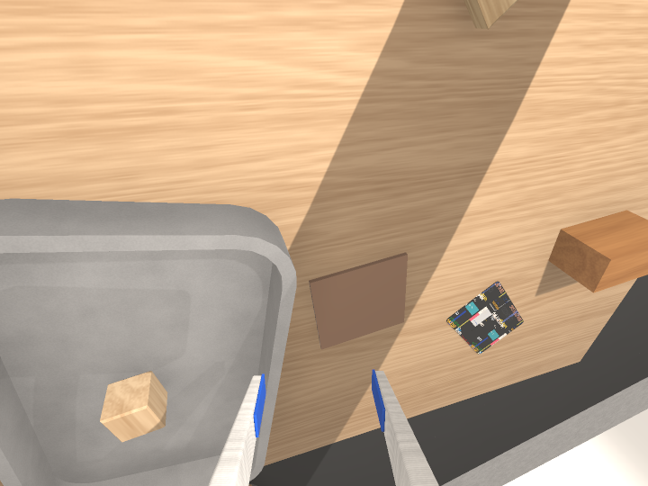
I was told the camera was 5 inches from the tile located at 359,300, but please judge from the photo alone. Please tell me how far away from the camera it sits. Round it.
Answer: Roughly 9 inches
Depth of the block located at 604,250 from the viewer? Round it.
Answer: Roughly 10 inches
